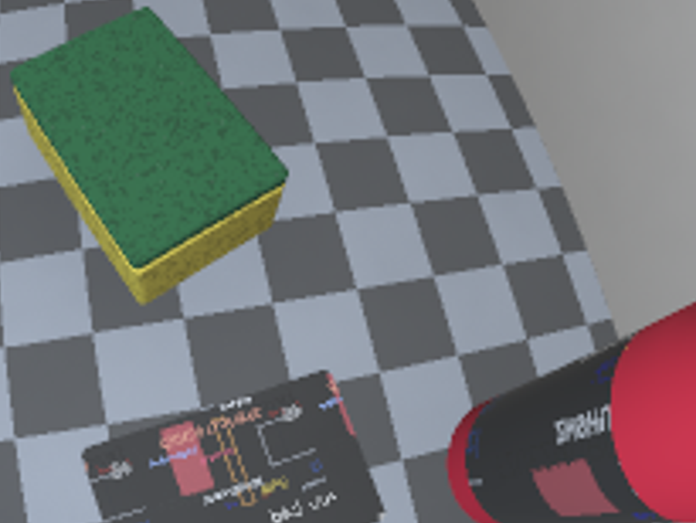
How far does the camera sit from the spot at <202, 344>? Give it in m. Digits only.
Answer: 0.2
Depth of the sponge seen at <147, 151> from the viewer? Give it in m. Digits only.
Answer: 0.18
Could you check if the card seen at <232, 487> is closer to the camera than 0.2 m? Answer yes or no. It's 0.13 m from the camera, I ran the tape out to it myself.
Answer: Yes
